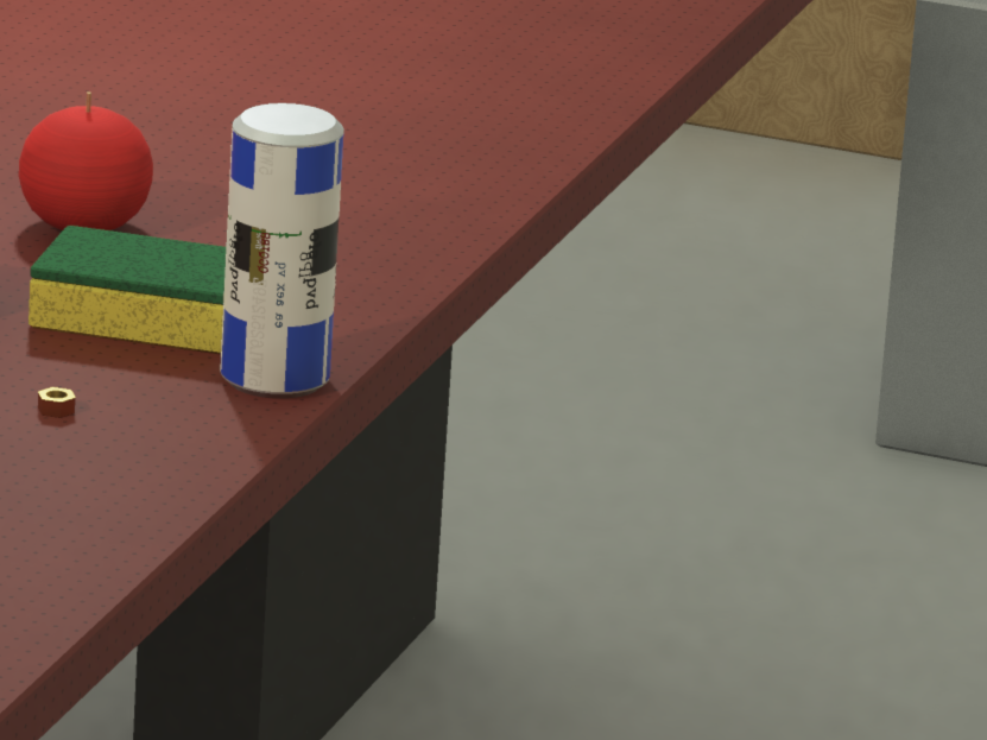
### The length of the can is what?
0.5 feet.

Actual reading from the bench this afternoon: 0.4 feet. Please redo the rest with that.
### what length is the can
0.4 feet.

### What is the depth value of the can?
8 feet.

